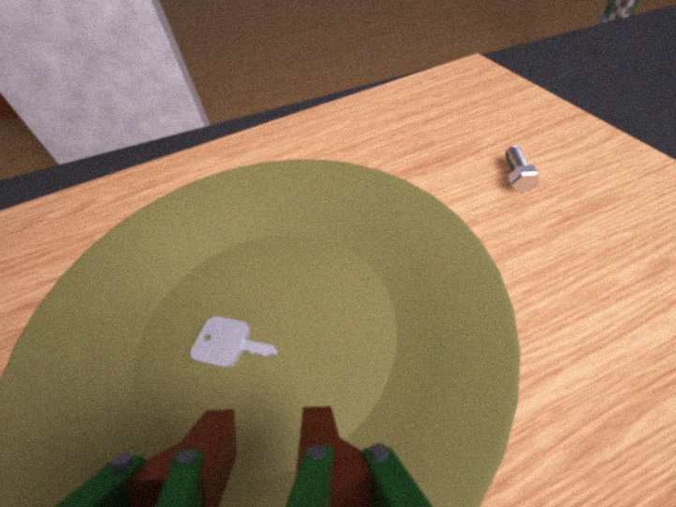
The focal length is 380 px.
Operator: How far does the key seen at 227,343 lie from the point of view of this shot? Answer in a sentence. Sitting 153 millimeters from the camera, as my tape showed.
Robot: You said it's 153 millimeters.
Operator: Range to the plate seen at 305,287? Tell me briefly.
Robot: 170 millimeters.
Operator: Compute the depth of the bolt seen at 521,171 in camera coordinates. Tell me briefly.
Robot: Depth: 188 millimeters.
